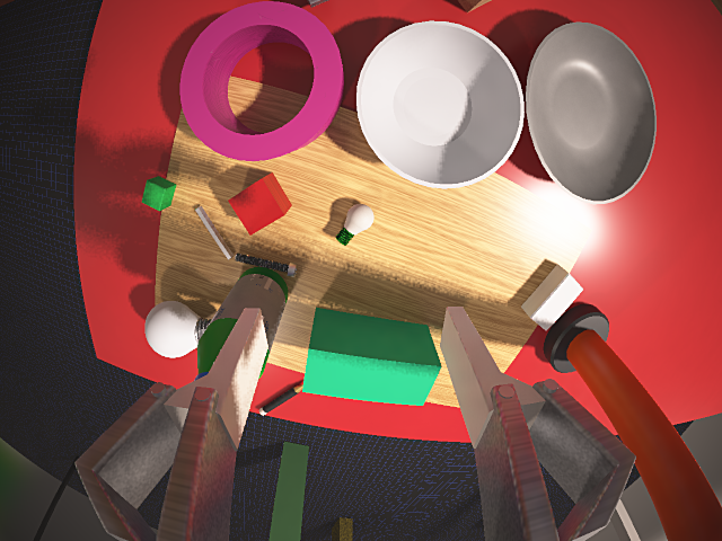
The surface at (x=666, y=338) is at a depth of 353 millimetres.
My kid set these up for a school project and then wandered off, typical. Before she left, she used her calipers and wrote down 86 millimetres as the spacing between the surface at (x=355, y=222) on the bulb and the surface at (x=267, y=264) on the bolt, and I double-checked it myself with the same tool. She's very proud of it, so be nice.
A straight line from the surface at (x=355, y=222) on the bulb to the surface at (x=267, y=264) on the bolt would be 86 millimetres long.
